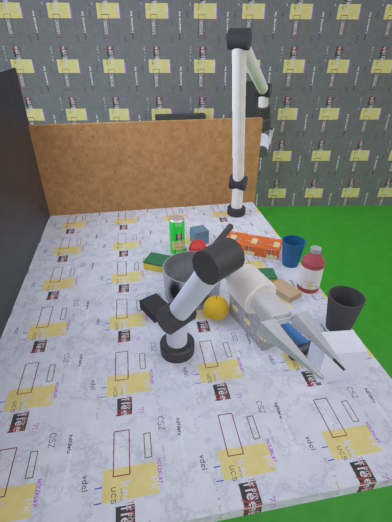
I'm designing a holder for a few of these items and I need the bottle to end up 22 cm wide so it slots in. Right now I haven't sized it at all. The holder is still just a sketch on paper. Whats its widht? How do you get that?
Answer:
Depth: about 102.7 cm
Endpoints: (300, 267), (322, 271)
Size in pixels = sqrt((322 - 300)^2 + (271 - 267)^2) = 22 px
Focal length: about 350 px
Real size = depth * size in pixels / focal length = 102.7 * 22 / 350 = 6.5 cm
